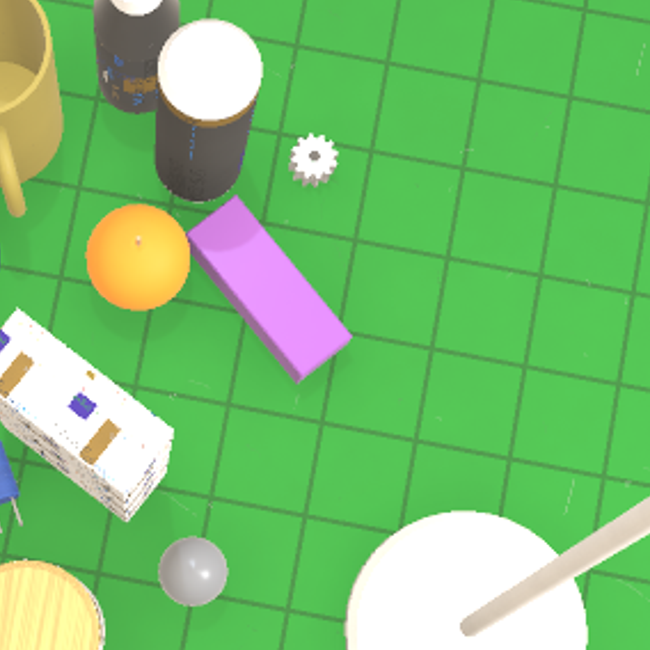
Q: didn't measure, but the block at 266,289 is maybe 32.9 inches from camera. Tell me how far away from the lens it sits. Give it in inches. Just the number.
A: 29
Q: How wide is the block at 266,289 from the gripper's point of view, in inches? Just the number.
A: 1.6
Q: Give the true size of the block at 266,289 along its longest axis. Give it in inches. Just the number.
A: 4.2
